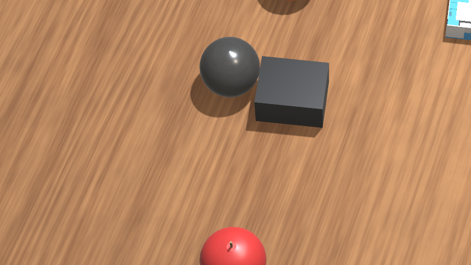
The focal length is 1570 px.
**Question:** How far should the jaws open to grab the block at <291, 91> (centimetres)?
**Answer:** 8 cm

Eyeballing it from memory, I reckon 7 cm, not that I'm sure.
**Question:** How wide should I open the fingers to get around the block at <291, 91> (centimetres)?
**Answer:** 8 cm

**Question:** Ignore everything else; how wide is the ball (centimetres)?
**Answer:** 7 cm

